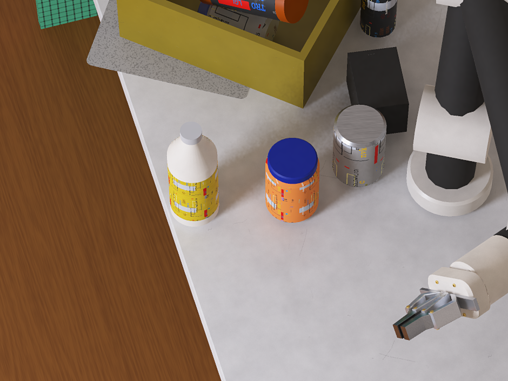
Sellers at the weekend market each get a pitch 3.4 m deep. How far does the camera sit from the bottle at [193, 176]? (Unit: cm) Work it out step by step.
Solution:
True size ≈ 6.8 cm
Edge pixels: (168, 175), (217, 173)
Apparent size = √((217 − 168)² + (175 − 173)²) = 49 px
Focal length ≈ 2500 px
Distance = focal length × true size / apparent size = 2500 × 6.8 / 49 = 346.9 cm
